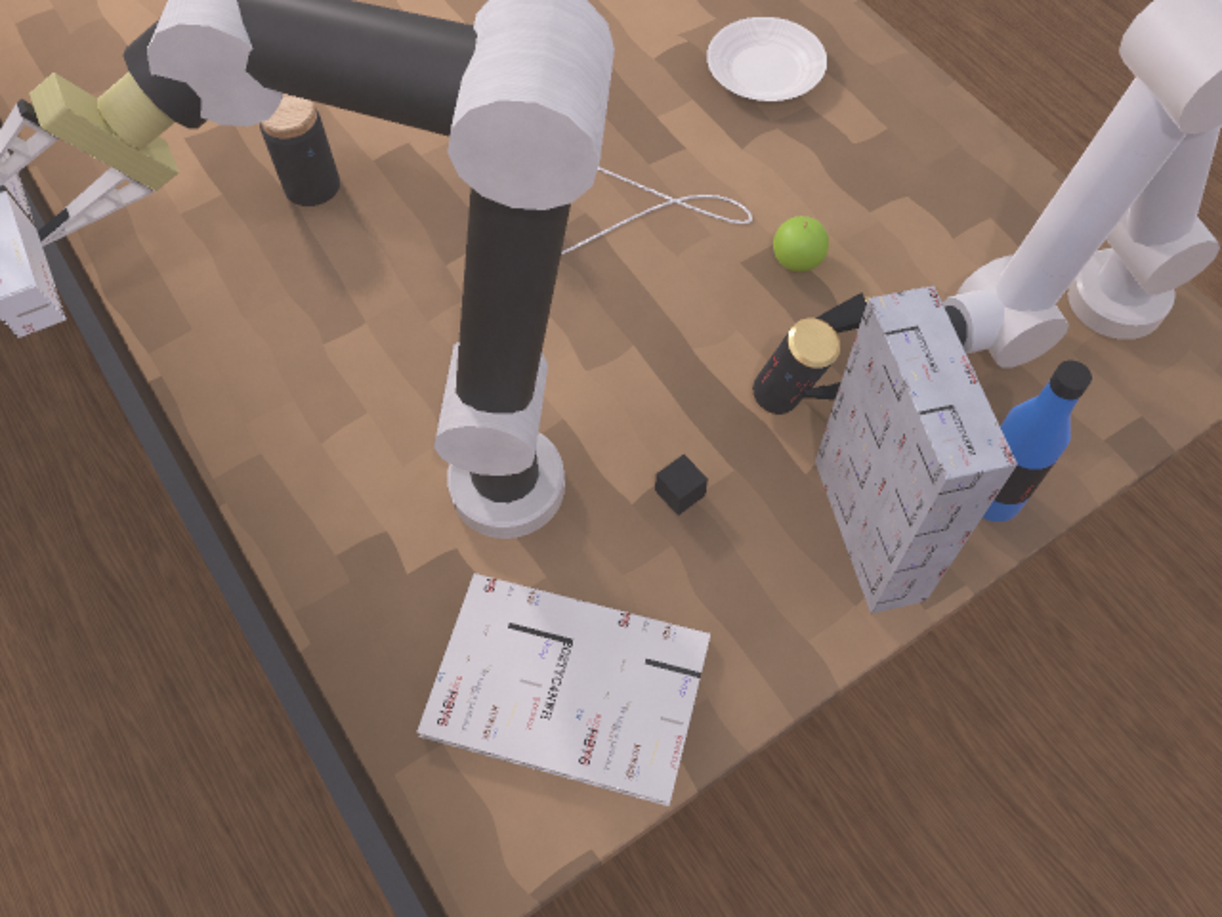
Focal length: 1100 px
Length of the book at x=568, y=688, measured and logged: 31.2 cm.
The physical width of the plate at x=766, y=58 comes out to 20.3 cm.
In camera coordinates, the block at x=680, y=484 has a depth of 146.6 cm.
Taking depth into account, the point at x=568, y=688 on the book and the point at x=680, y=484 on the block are 30.8 cm apart.
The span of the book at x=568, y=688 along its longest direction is 31.2 cm.
